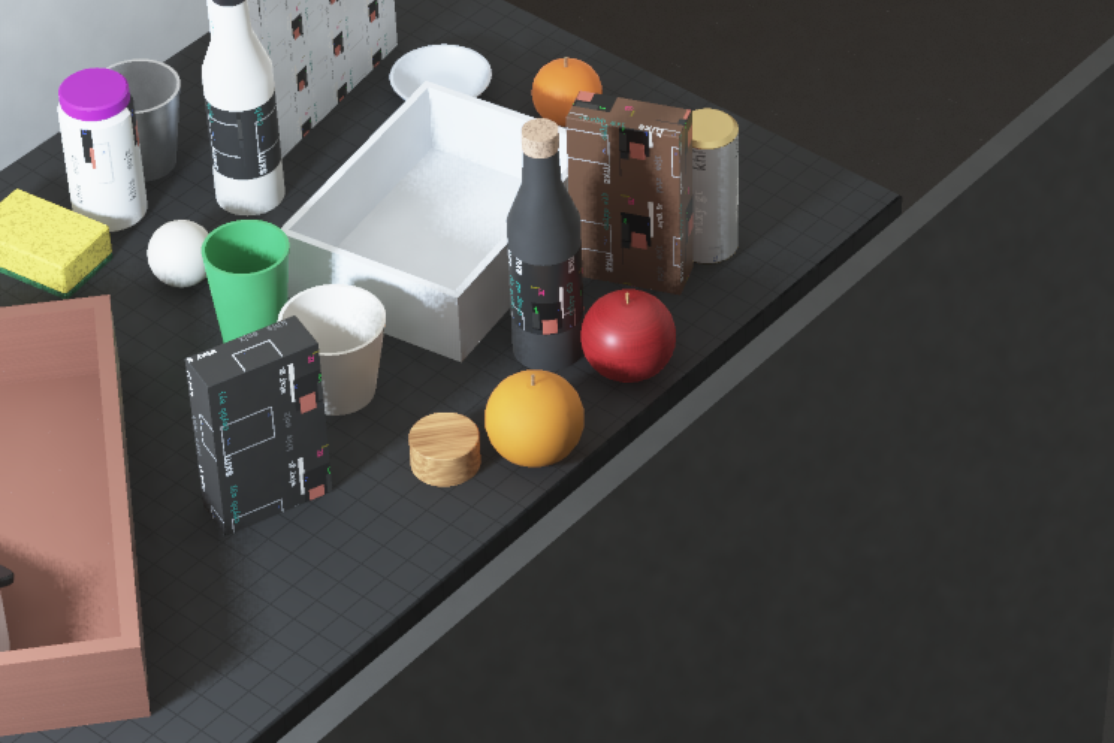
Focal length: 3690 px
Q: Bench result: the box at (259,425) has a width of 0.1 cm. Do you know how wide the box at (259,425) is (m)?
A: Roughly 0.1 m. The 0.1 cm figure must have the wrong number or unit.
